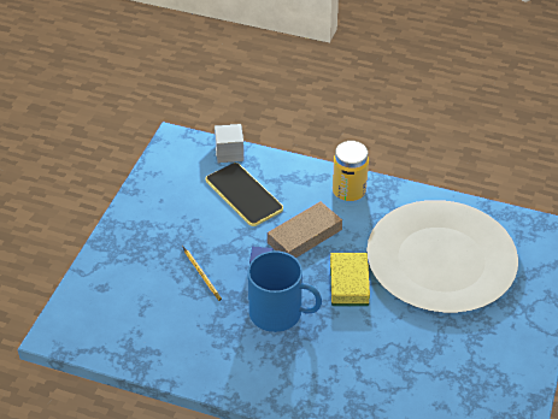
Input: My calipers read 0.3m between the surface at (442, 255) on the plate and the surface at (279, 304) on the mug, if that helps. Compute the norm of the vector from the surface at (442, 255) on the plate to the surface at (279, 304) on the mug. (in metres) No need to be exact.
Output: 0.3
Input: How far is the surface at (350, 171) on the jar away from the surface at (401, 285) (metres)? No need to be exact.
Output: 0.2
